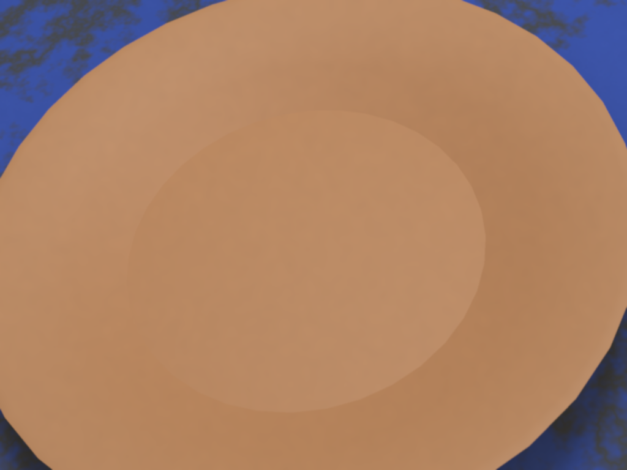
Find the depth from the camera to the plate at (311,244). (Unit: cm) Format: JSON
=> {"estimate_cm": 29.7}
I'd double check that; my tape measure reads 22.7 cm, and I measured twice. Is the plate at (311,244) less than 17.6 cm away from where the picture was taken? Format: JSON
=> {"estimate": false}
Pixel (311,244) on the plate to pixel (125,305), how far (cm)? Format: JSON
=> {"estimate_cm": 4.2}
